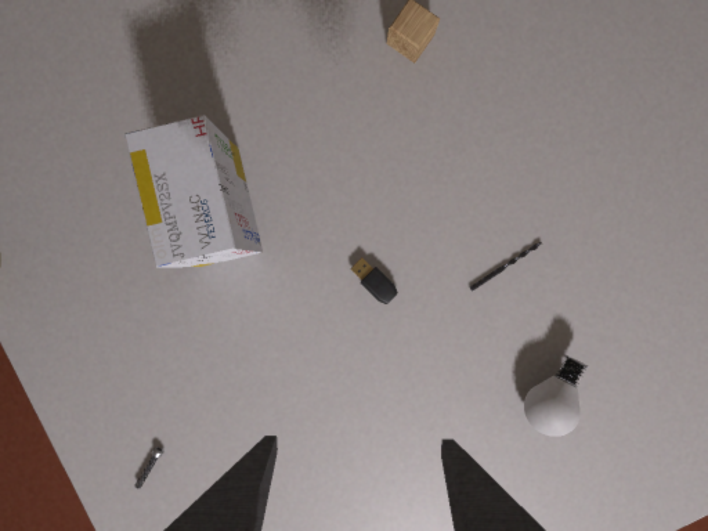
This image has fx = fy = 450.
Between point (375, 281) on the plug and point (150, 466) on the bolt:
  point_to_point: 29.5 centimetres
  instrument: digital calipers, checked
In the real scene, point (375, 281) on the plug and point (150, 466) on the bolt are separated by 29.5 centimetres, point to point.
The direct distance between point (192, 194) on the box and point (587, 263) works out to 38.5 centimetres.
